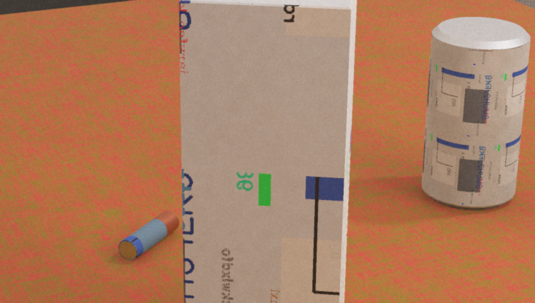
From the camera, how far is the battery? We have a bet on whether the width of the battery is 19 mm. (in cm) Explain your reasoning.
Physical span ≈ 1.4 cm
Edge pixels: (142, 226), (154, 243)
Apparent span = √((154 − 142)² + (243 − 226)²) = 21 px
Focal length ≈ 1200 px
Depth = focal length × physical span / apparent span = 1200 × 1.4 / 21 = 80.0 cm
